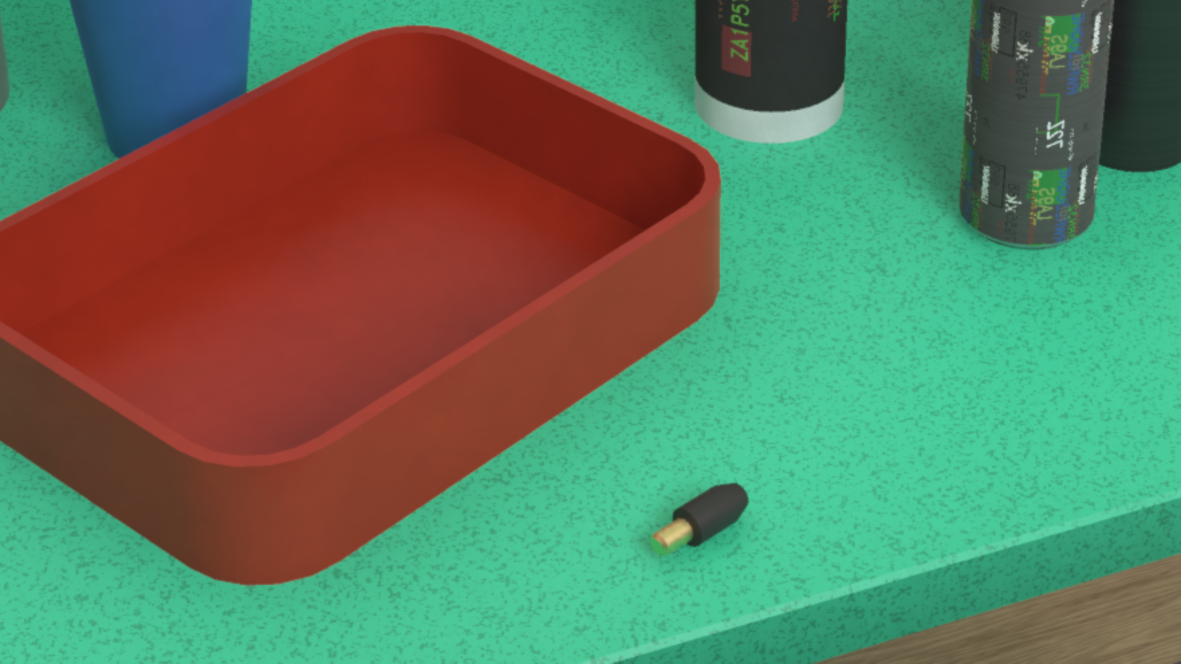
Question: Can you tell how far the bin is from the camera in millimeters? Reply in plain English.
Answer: 1108 millimeters.

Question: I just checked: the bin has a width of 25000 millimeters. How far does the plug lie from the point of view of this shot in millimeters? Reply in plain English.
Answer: Maybe 980 millimeters.

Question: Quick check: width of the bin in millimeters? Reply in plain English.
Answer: That 25000 millimeters doesn't fit this picture. I'd estimate 270 millimeters.

